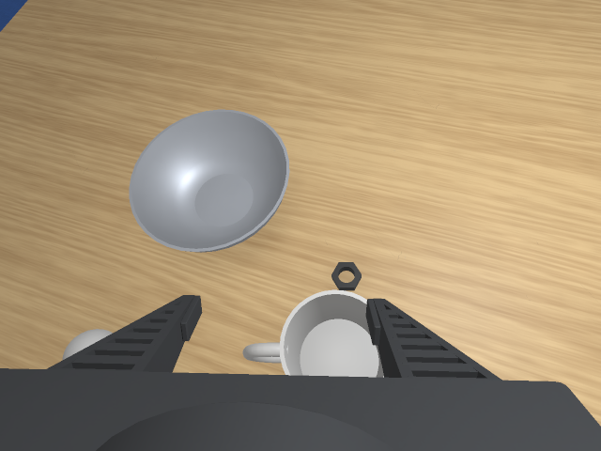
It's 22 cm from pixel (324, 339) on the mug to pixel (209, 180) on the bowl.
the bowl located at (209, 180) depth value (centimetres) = 43.7
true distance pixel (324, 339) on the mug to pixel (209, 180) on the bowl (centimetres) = 22
